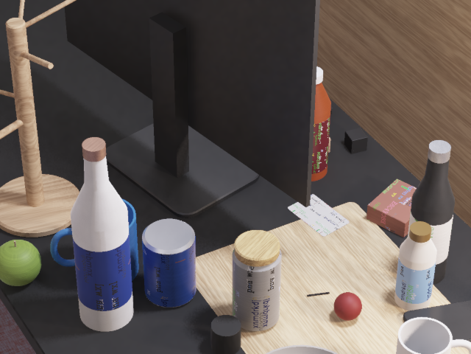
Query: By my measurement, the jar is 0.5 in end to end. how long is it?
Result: That 0.5 in doesn't fit this picture. I'd estimate 0.5 ft.
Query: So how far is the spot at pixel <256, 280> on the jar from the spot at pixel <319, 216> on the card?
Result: ~0.9 ft
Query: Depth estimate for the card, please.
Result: 7 ft.
